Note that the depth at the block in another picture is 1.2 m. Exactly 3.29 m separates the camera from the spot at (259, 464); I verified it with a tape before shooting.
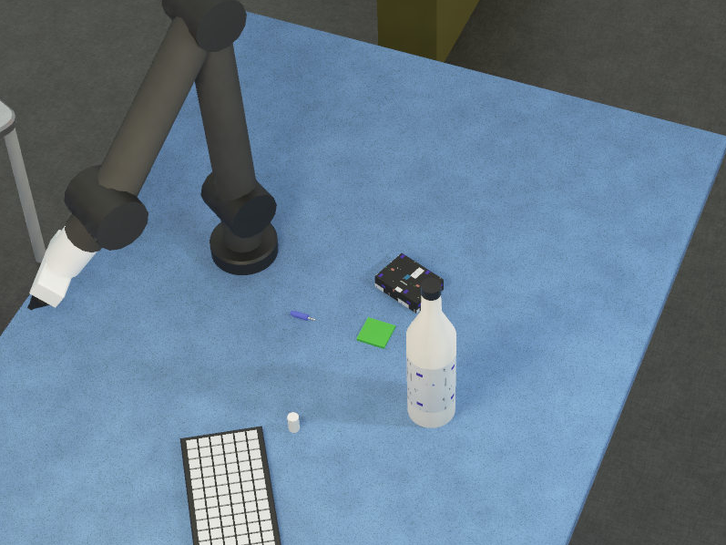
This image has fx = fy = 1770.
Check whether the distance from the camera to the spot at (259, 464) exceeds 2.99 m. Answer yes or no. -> yes
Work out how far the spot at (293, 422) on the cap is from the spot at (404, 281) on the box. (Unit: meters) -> It comes to 0.41 m.
